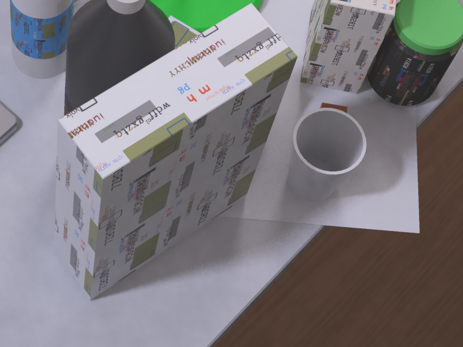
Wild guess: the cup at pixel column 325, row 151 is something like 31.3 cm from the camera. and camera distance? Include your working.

True span ≈ 6.6 cm
Endpoints: (294, 128), (346, 176)
Span in the image = sqrt((346 - 294)^2 + (176 - 128)^2) = 71 px
Focal length ≈ 1260 px
Distance = focal length * true span / span in the image = 1260 * 6.6 / 71 = 117.1 cm
